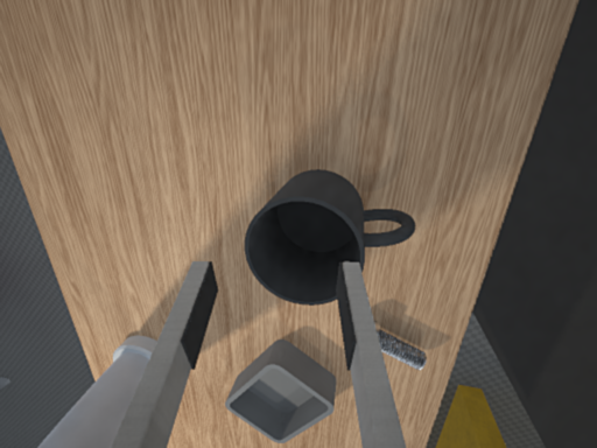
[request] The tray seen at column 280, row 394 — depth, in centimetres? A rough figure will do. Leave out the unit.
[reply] 37
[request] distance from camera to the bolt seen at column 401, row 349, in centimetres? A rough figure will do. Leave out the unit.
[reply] 28
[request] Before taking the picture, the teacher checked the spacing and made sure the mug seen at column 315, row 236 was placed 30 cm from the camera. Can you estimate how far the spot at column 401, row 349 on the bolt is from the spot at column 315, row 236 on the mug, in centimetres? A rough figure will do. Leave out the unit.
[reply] 16
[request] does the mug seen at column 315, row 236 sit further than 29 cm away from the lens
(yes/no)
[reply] yes
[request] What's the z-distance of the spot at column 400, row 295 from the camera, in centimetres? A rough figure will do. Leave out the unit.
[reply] 31
